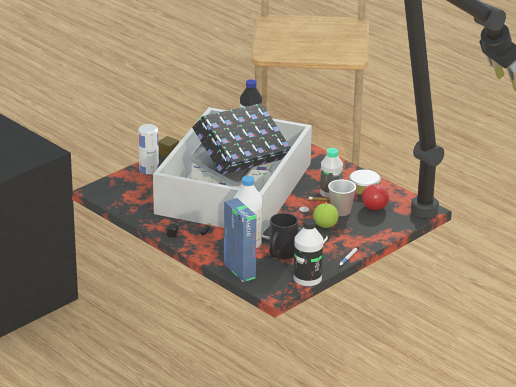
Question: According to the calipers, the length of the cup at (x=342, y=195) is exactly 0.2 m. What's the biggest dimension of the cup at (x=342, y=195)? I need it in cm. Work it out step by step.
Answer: Real size = 20.0 cm (from the question)
So the length is 20.0 cm.
